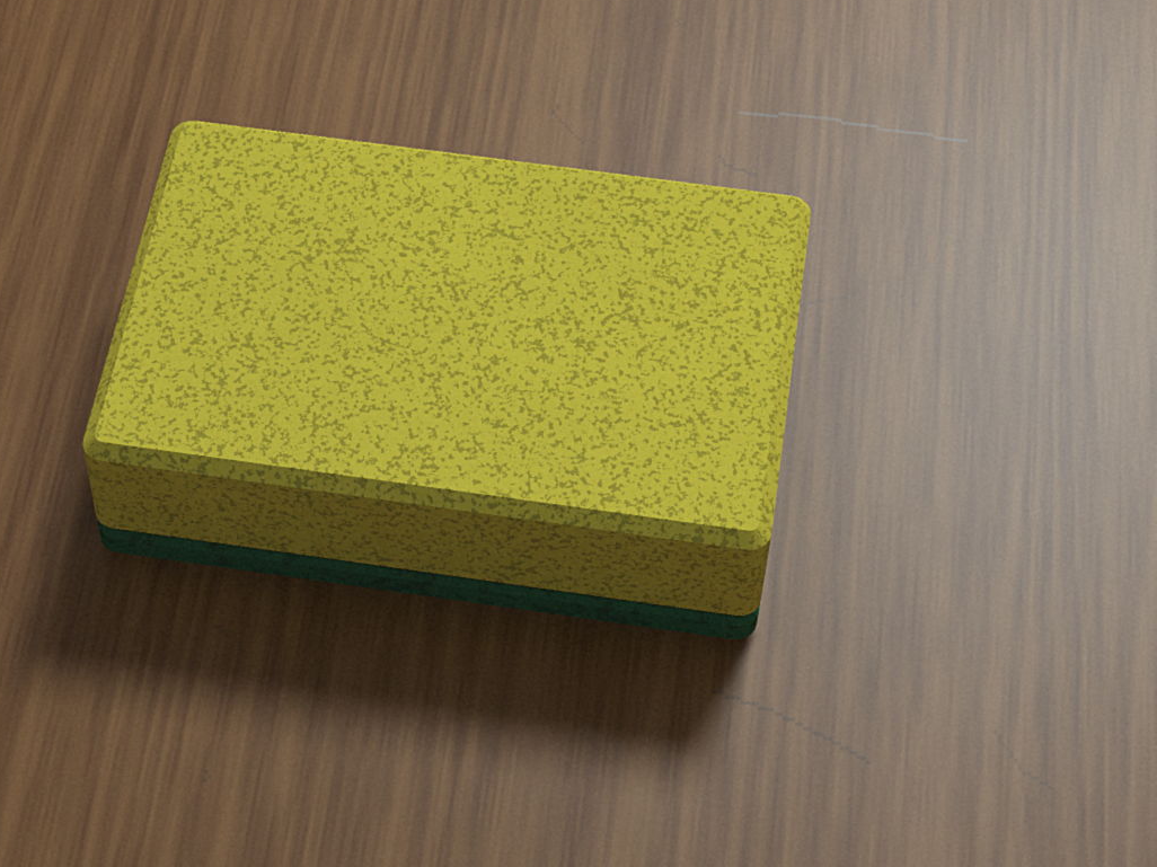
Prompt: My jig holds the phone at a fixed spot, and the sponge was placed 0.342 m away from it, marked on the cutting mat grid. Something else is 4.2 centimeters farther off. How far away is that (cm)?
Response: 38.4 centimeters.

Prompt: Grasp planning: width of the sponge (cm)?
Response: Approximately 5.5 centimeters.

